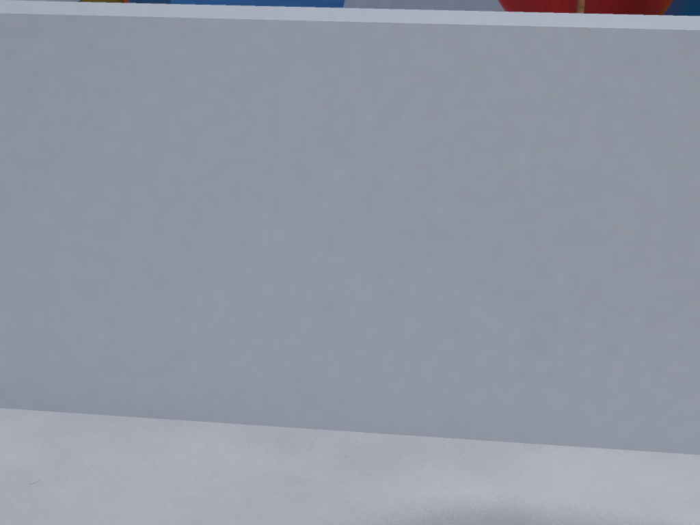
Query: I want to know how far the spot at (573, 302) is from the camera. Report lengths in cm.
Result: 51.5 centimeters
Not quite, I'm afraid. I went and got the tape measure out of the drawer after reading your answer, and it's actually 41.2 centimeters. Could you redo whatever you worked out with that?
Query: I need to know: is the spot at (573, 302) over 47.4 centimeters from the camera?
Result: no
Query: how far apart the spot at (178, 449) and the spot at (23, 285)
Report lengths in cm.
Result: 5.2 centimeters
